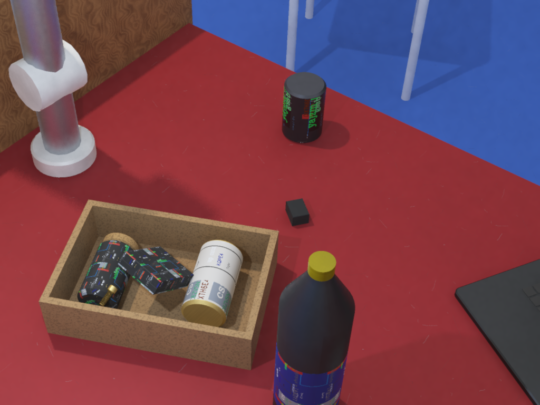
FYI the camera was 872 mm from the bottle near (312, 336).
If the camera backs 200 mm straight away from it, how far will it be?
1072 mm
